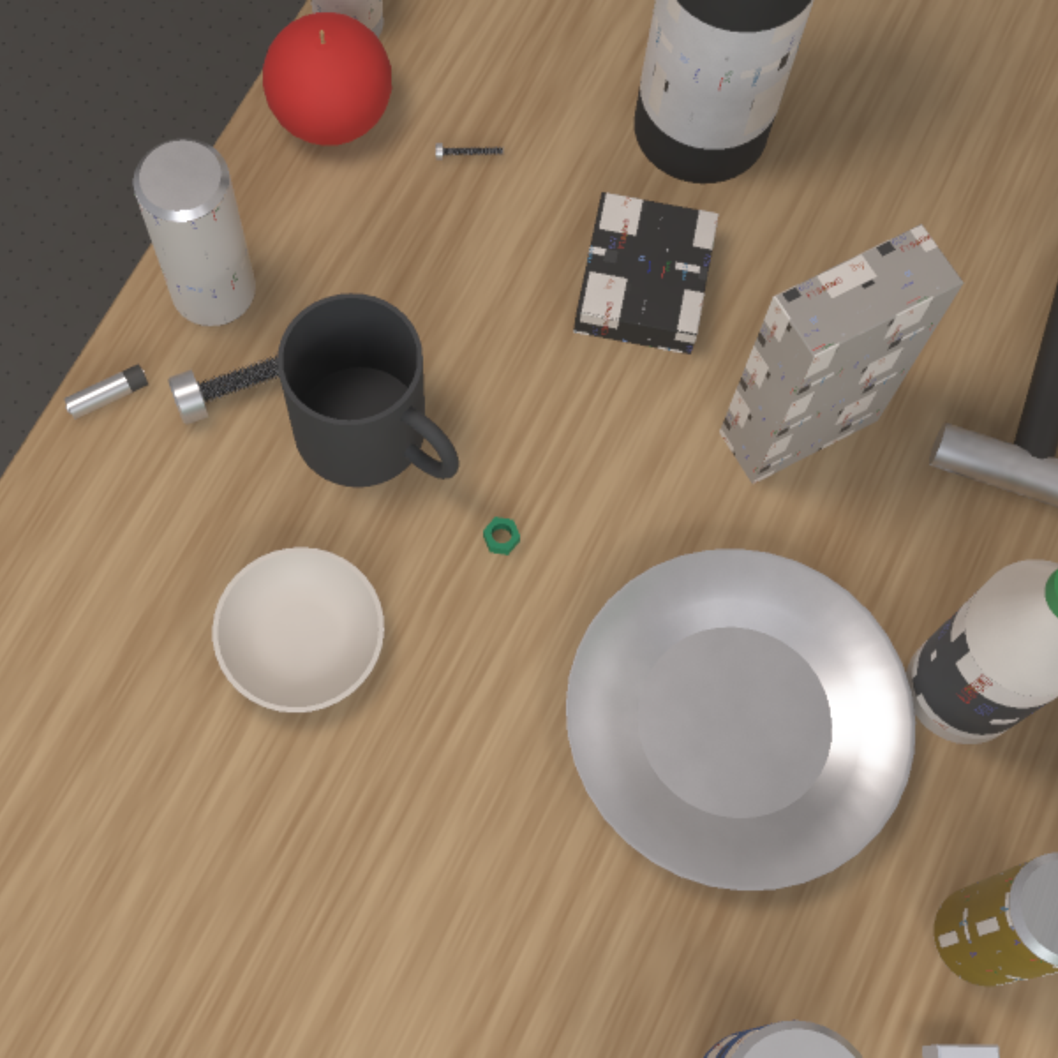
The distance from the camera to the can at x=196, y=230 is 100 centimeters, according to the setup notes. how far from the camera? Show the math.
Distance = 100.0 cm (given)
So the depth is 100.0 cm.
